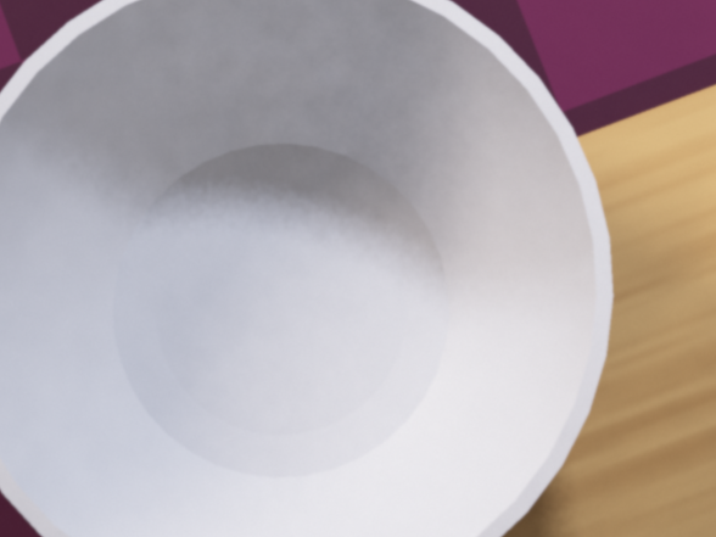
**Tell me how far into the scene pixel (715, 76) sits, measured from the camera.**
59.8 cm

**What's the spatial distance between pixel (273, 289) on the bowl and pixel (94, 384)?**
4 cm

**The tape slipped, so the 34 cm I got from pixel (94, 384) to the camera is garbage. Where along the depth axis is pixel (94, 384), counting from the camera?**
58.1 cm

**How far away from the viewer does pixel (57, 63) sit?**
55.8 cm

